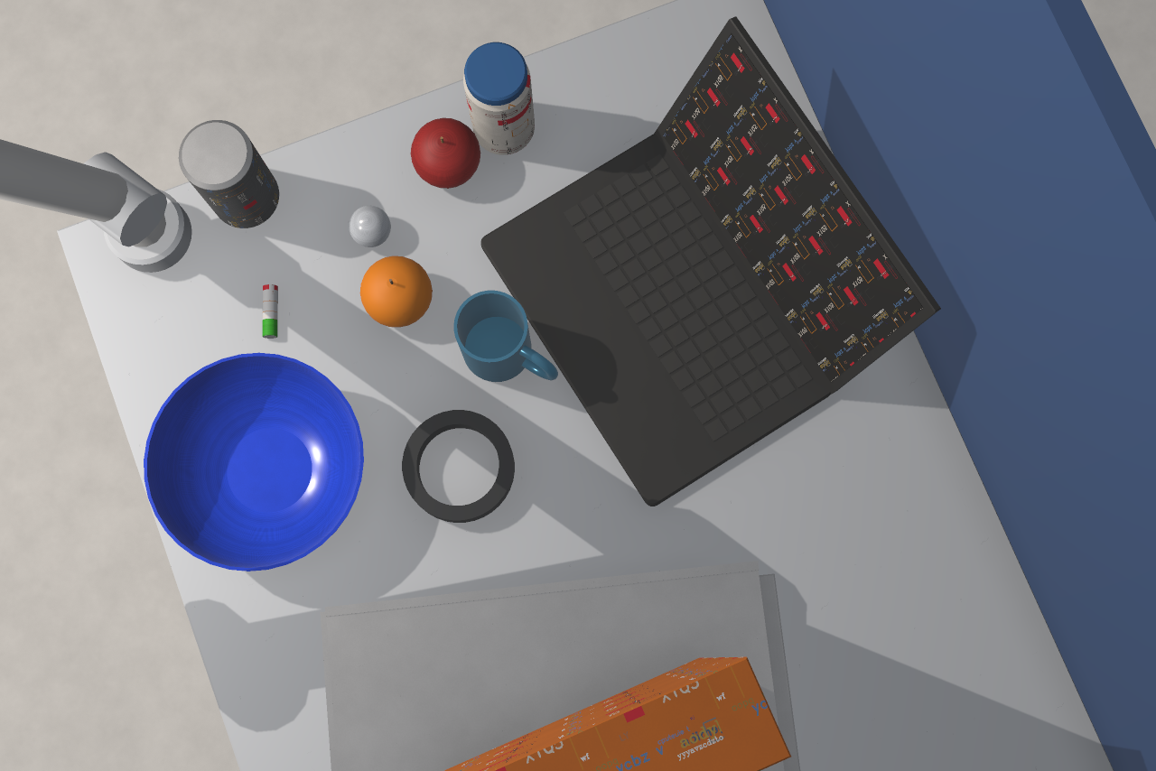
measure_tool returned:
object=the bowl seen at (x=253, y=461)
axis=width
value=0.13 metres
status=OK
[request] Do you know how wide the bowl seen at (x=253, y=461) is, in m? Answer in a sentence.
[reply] Edge to edge, the bowl seen at (x=253, y=461) spans 0.13 metres.
